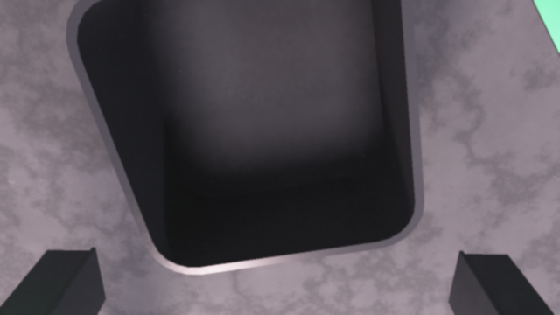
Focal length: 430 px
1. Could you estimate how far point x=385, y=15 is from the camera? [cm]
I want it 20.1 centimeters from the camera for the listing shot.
Approximately 23.3 centimeters.
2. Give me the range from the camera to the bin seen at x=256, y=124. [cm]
Approximately 30.9 centimeters.
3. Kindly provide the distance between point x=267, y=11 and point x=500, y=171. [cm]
Approximately 21 centimeters.
